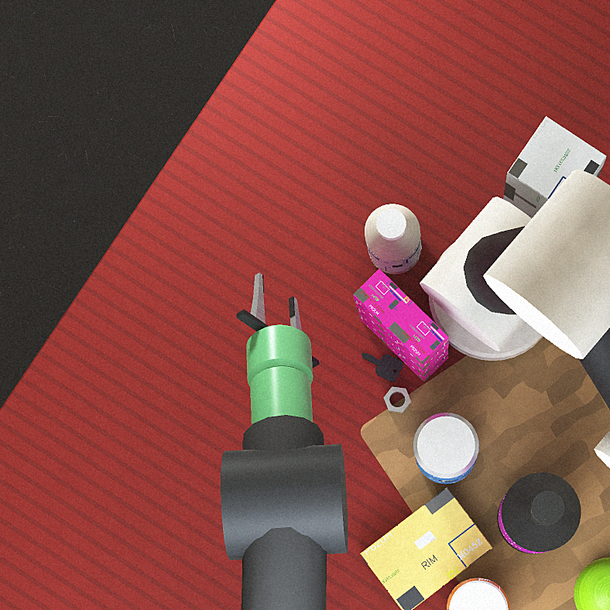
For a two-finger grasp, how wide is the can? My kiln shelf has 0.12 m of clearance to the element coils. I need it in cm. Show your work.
Depth: about 193.1 cm
Edge pixels: (413, 448), (478, 448)
Size in the image = 478 - 413 = 65 px
Focal length: about 1930 px
True size = depth * size in the image / focal length = 193.1 * 65 / 1930 = 6.5 cm
